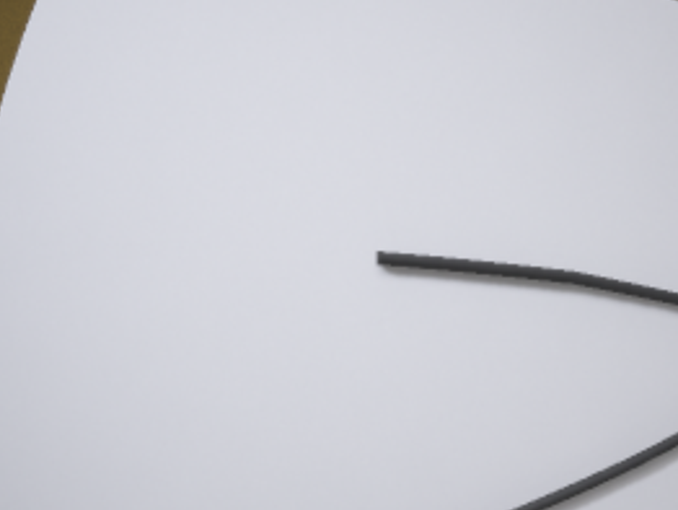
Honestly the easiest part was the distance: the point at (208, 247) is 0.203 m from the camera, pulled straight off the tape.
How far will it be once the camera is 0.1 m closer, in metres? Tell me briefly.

Going by the figure you gave, it's 0.103 m.

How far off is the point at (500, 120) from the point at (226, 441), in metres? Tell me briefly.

The distance from the point at (226, 441) to the point at (500, 120) is 0.152 m.

